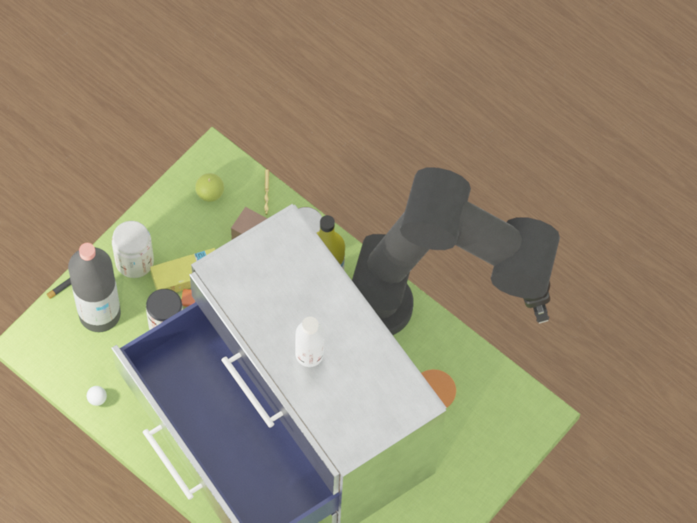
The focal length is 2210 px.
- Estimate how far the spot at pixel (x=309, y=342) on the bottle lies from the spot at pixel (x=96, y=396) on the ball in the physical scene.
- It's about 0.61 metres.
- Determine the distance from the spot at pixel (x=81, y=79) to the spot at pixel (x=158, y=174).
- Straight line: 0.35 metres.
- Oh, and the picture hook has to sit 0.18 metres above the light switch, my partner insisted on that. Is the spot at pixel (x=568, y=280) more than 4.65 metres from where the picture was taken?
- yes
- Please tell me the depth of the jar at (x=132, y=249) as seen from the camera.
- Estimated at 4.53 metres.
